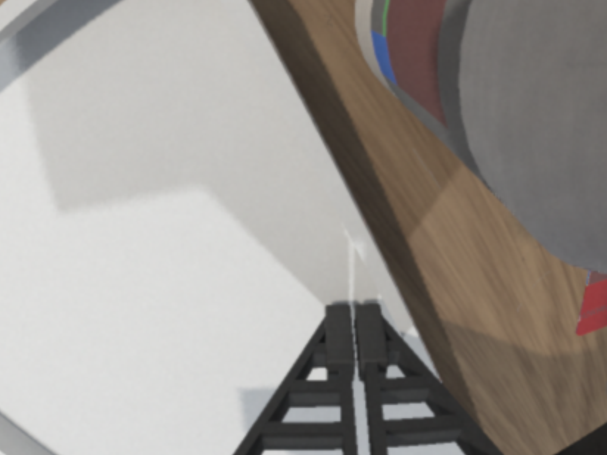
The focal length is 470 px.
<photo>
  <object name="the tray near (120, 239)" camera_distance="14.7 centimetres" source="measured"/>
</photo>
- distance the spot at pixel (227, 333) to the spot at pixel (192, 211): 5.3 centimetres
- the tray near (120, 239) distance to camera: 14.7 centimetres
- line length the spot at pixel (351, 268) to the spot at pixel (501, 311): 7.7 centimetres
